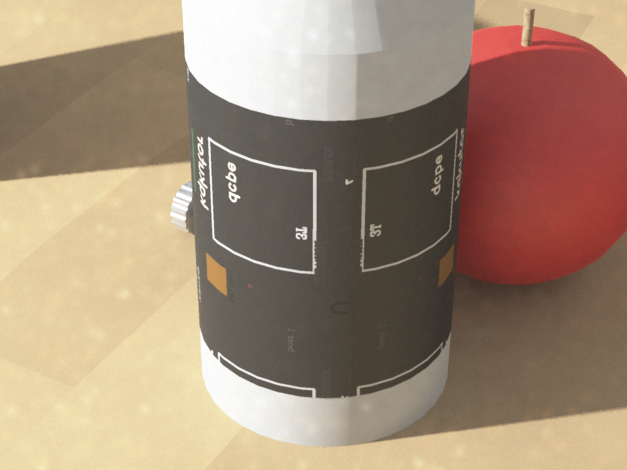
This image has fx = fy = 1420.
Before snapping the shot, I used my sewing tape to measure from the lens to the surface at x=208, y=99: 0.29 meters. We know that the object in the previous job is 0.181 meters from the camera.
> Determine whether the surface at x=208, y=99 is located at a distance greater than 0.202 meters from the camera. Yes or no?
yes
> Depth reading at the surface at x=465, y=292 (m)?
roughly 0.377 meters
